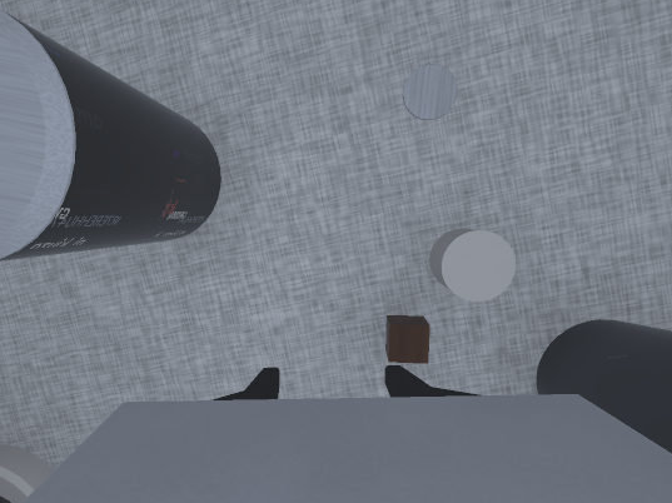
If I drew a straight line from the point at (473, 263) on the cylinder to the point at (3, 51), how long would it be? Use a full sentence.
The distance from the point at (473, 263) on the cylinder to the point at (3, 51) is 17.2 cm.
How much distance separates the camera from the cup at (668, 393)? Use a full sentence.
In camera coordinates, the cup at (668, 393) has a depth of 12.9 cm.
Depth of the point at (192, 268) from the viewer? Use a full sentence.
The camera sees the point at (192, 268) at a depth of 22 cm.
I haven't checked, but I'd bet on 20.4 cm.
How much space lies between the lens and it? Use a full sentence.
The range from the camera to the point at (192, 268) is 22 cm.
